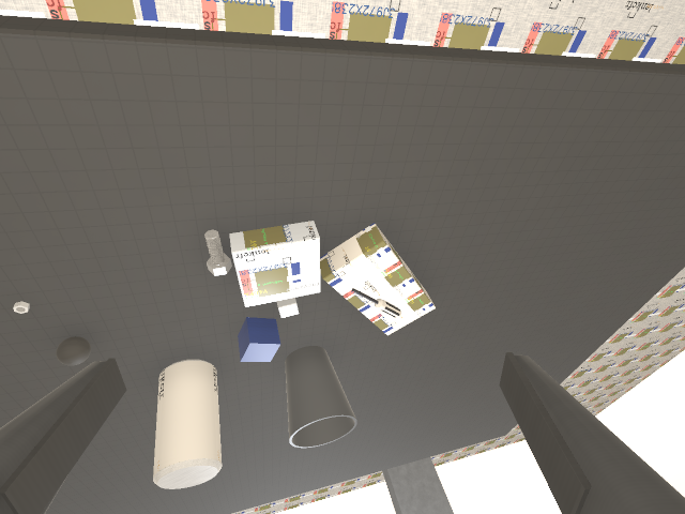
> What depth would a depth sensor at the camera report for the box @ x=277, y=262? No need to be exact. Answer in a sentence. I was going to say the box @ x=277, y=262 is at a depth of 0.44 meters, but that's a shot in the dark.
The box @ x=277, y=262 is at a depth of 0.34 meters.
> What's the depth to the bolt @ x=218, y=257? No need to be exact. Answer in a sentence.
In camera coordinates, the bolt @ x=218, y=257 has a depth of 0.34 meters.
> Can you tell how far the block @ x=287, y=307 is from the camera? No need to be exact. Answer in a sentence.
The block @ x=287, y=307 has a depth from the camera of 0.4 meters.
